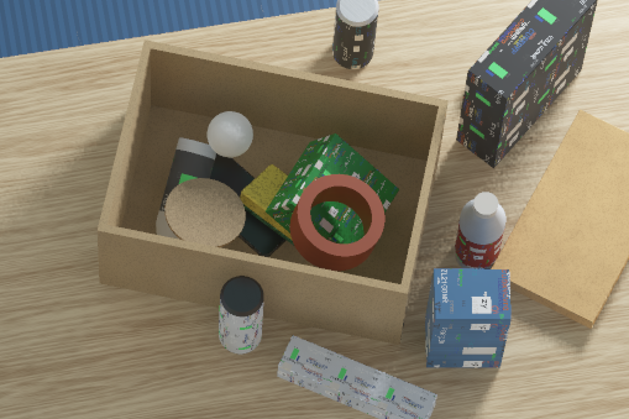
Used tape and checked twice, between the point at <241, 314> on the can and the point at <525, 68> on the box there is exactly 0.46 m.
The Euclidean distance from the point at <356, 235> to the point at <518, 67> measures 0.29 m.
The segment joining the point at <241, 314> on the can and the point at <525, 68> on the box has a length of 0.46 m.
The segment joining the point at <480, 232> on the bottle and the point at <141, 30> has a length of 1.19 m.
